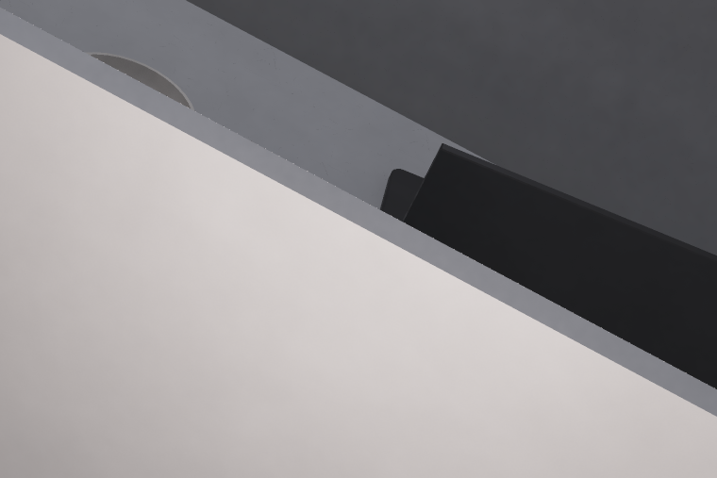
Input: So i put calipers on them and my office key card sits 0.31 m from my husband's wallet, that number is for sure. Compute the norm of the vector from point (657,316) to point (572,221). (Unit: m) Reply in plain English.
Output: The distance is about 0.11 m.
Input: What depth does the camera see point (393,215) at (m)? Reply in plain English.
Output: 2.11 m.
